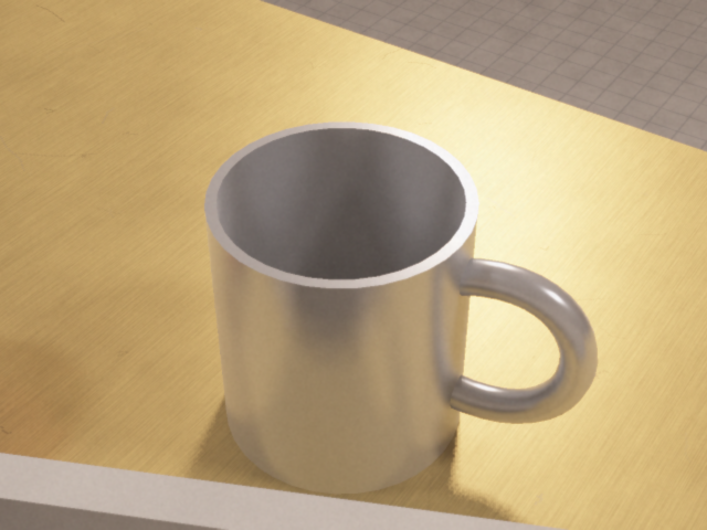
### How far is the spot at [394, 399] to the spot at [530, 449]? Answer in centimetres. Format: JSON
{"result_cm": 5.5}

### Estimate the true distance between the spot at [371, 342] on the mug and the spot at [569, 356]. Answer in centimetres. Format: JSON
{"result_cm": 5.1}

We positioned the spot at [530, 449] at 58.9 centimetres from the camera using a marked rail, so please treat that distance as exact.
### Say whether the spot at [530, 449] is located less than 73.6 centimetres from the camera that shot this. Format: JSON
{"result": true}

